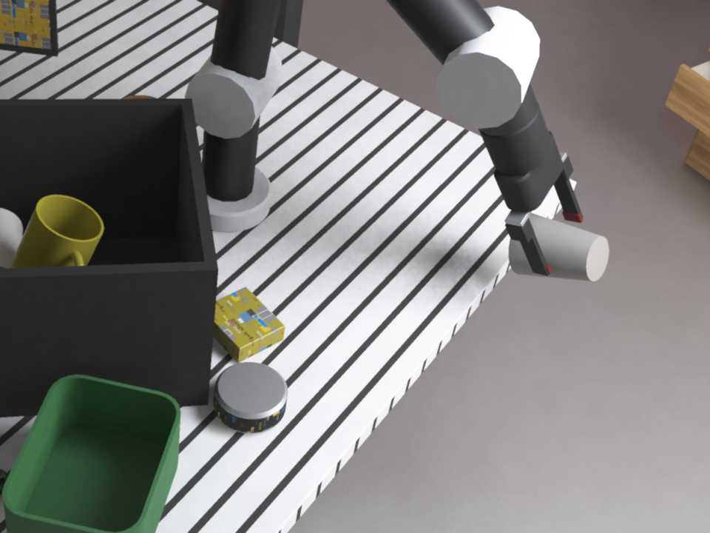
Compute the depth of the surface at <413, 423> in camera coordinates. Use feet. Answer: 7.1
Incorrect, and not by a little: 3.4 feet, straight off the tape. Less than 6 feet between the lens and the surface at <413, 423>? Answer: yes
